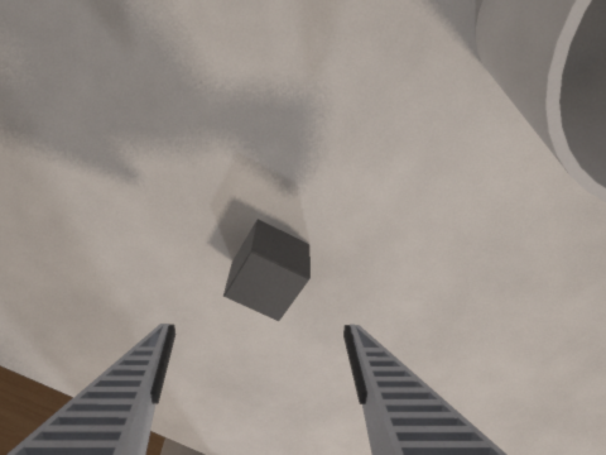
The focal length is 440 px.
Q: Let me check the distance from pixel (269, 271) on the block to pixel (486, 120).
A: 11.9cm.
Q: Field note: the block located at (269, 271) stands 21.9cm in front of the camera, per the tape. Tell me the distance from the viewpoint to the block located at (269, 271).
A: 21.9cm.
